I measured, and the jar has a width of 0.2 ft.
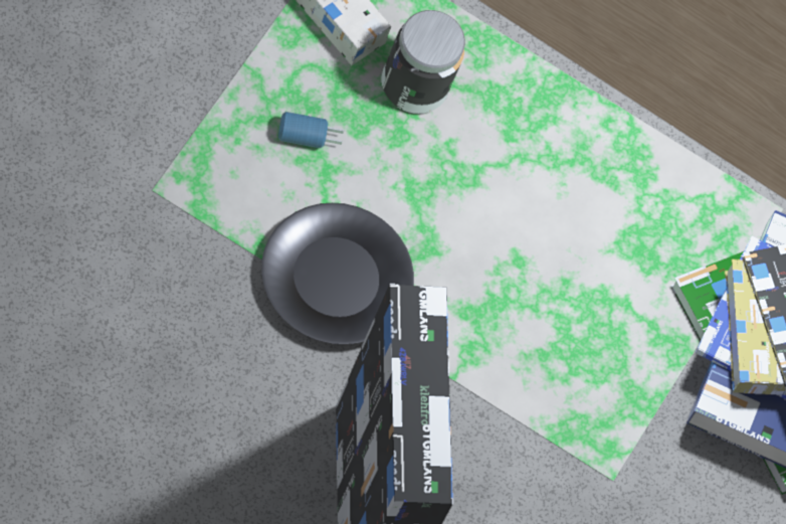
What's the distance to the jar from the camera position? 11.2 ft
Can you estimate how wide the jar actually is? 0.2 ft
